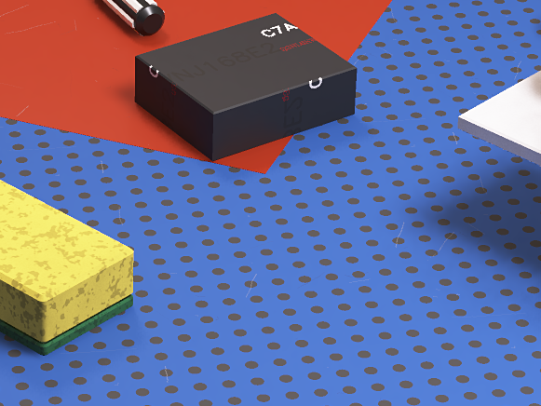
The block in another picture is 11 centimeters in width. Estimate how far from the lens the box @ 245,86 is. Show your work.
Actual size: about 9.9 cm
Opposite edges: (152, 115), (340, 57)
Size in the image = sqrt((340 - 152)^2 + (115 - 57)^2) = 197 px
Focal length: about 2780 px
Depth = focal length * actual size / size in the image = 2780 * 9.9 / 197 = 139.7 cm
